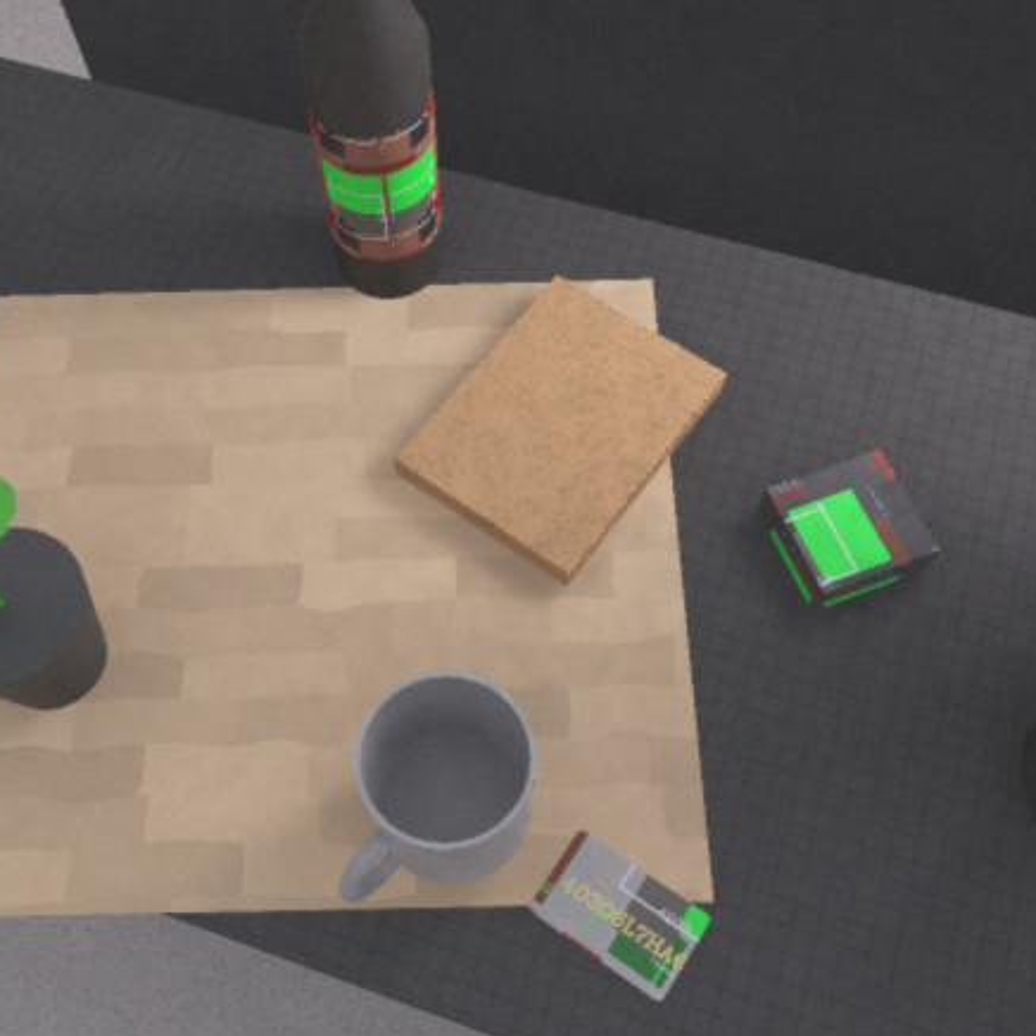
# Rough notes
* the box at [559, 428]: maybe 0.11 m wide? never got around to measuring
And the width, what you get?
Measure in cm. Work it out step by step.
Depth ~ 75.5 cm
Edge pixels: (480, 360), (643, 487)
Size in the image = sqrt((643 - 480)**2 + (487 - 360)**2) = 207 px
Focal length ~ 1170 px
True size = depth * size in the image / focal length = 75.5 * 207 / 1170 = 13.4 cm
